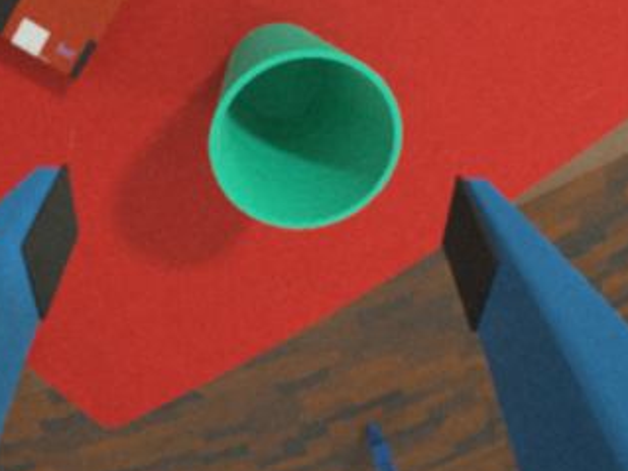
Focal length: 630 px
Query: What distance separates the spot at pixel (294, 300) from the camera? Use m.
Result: I'd estimate 0.415 meters.
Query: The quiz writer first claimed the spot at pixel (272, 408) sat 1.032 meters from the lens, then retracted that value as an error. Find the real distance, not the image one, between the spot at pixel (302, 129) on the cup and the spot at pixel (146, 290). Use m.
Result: ~0.152 meters
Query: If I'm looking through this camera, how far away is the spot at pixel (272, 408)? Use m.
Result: Around 1.731 meters.
